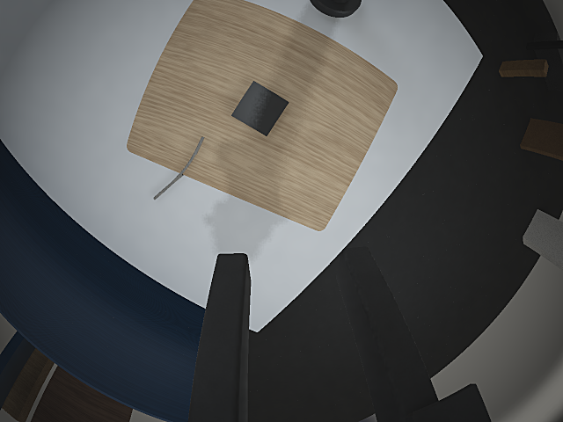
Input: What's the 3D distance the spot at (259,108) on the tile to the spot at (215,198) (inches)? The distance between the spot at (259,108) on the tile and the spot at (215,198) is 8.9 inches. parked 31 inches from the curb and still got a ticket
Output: 8.9 inches.
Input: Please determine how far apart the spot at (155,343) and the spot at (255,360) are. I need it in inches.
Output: 88.4 inches.
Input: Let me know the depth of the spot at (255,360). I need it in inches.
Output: 90.6 inches.
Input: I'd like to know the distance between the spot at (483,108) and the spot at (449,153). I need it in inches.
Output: 29.1 inches.
